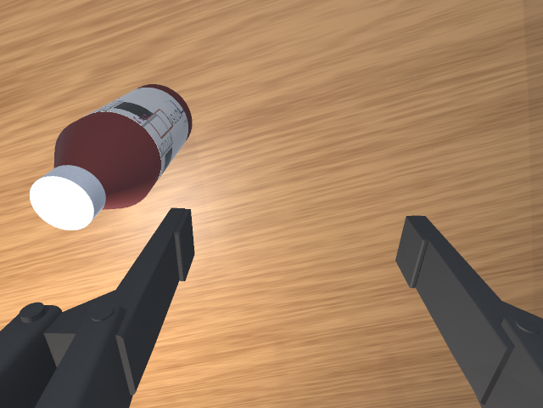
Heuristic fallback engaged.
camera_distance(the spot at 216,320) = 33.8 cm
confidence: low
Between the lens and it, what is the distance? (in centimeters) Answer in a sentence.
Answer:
The spot at 216,320 sits about 41.7 cm away.
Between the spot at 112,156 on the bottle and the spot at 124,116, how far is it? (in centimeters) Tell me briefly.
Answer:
About 3.3 cm apart.
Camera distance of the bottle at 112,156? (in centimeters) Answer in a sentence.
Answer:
The camera is 18.2 cm from the bottle at 112,156.
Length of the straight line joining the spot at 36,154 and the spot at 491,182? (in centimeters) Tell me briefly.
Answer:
~42.6 cm
